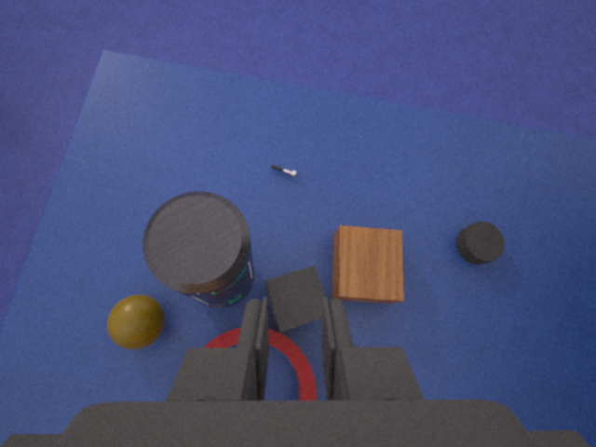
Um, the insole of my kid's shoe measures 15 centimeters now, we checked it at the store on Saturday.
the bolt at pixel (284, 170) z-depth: 33 centimeters.
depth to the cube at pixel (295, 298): 27 centimeters.
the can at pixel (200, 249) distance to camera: 18 centimeters.
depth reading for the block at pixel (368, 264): 29 centimeters.
